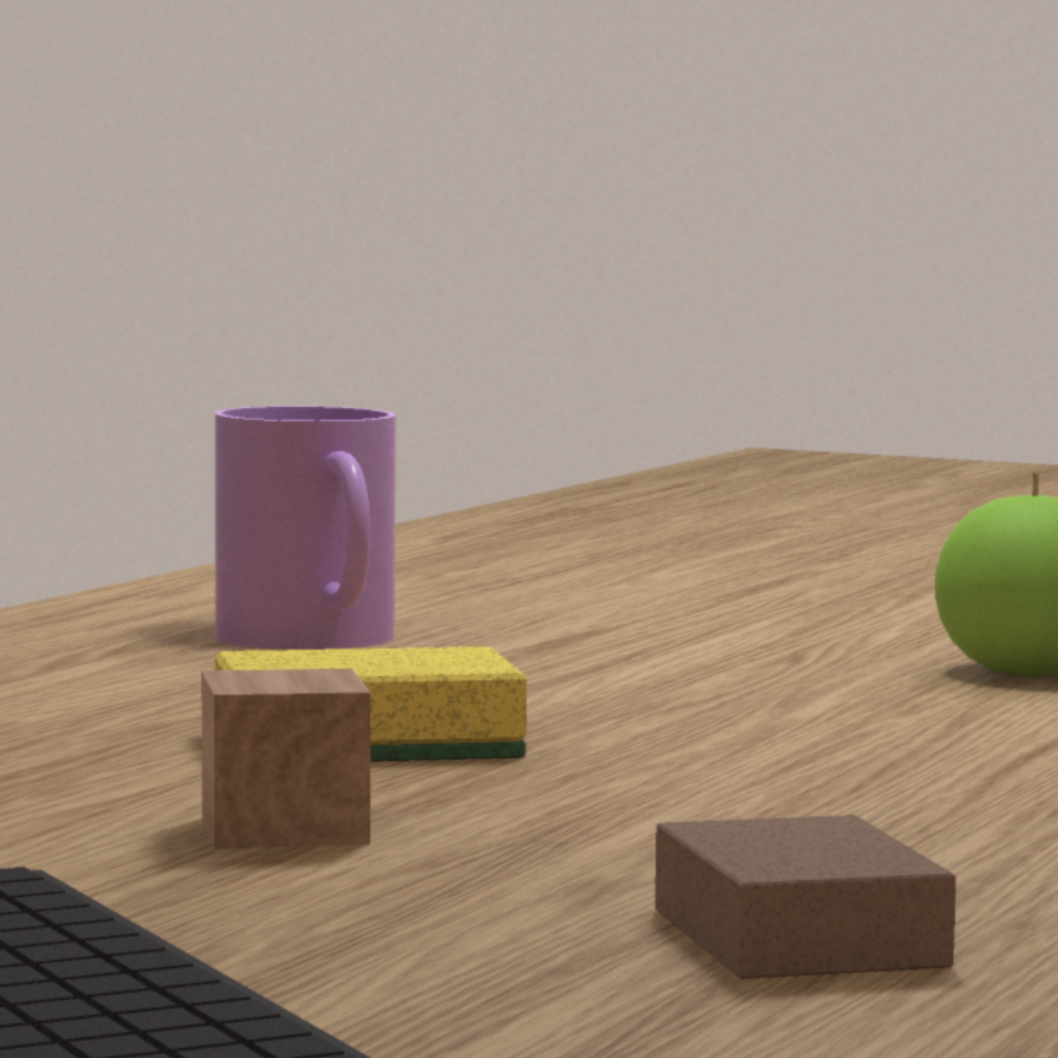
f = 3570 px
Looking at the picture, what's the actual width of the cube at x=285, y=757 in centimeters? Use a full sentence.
In reality, the cube at x=285, y=757 is 5.3 cm wide.
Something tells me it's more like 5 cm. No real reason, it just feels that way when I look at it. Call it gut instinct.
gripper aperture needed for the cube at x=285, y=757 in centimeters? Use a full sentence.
The true width of the cube at x=285, y=757 is 5.3 cm.
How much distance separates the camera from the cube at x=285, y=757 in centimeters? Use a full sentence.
Seen from the camera, the cube at x=285, y=757 lies at a depth of 113.1 cm.
